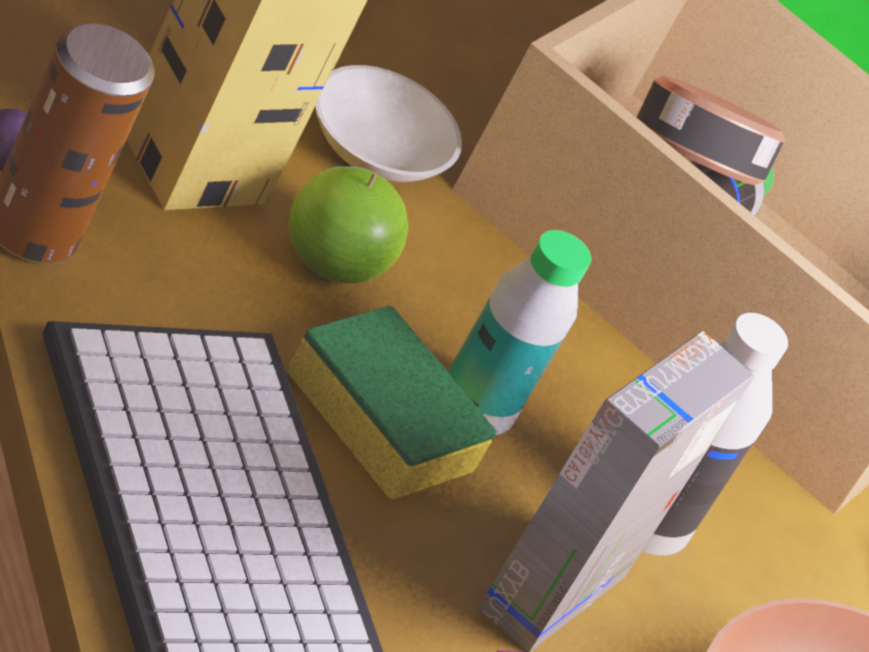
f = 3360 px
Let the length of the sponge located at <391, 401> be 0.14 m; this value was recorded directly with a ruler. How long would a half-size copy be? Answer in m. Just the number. 0.07
